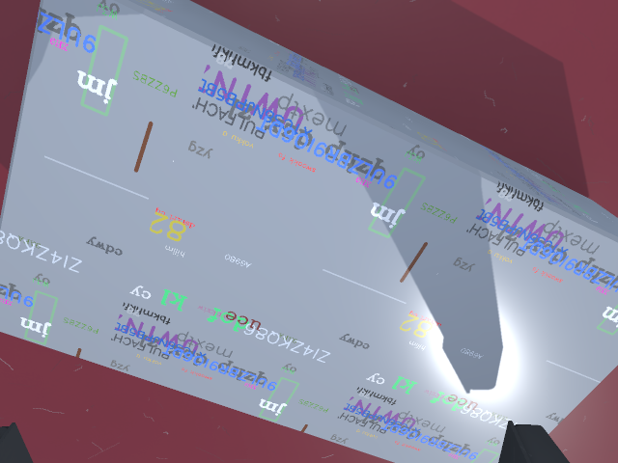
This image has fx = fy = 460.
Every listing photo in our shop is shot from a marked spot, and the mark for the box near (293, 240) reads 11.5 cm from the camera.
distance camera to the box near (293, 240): 11.5 cm
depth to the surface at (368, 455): 23.2 cm
